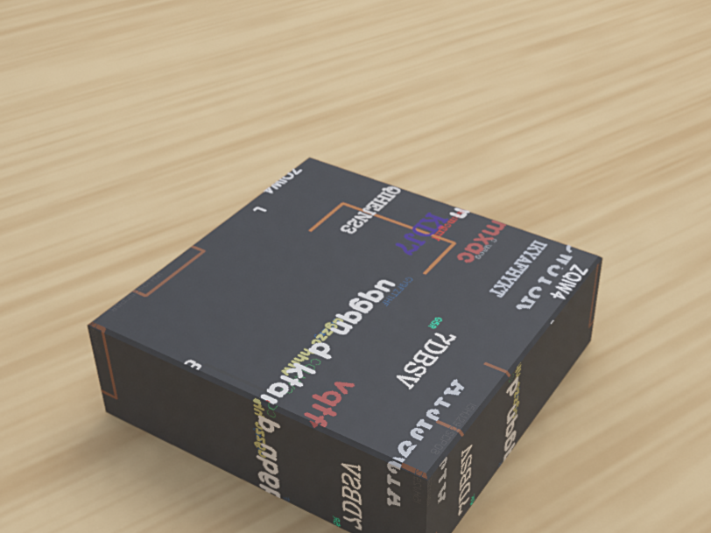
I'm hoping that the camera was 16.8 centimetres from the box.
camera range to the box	22.6 centimetres
